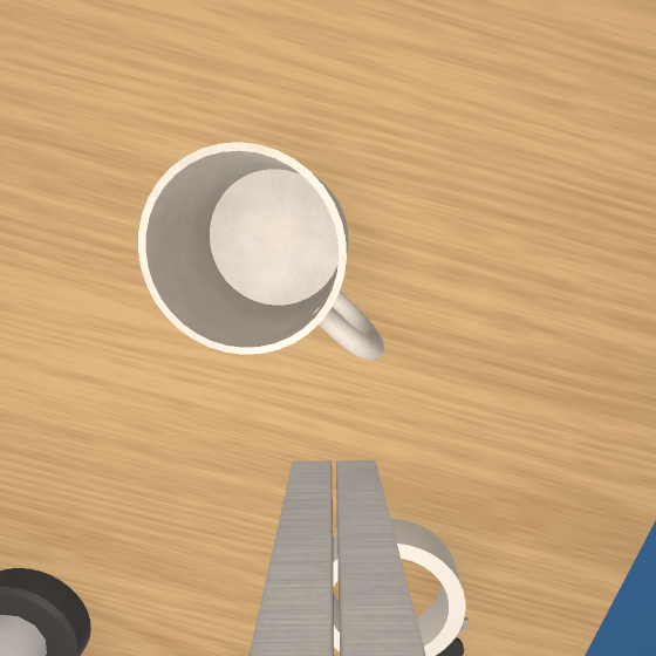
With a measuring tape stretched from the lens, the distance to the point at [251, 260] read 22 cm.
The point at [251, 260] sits 22 cm from the camera.
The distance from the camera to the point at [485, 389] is 23 cm.
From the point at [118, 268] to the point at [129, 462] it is 10 cm.
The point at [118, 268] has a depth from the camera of 23 cm.
